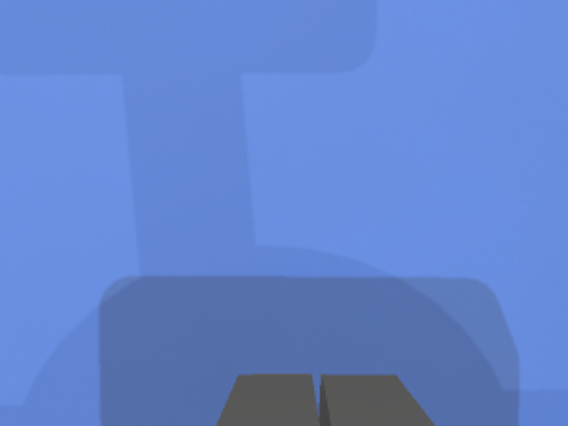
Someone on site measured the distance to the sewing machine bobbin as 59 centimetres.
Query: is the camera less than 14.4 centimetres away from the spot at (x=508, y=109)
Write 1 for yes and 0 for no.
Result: 1
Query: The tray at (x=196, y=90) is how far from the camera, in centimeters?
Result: 11 centimetres.
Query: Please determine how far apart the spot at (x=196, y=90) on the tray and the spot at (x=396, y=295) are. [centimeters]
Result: 3.7 centimetres.
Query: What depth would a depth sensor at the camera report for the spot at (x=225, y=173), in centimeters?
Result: 11.3 centimetres.
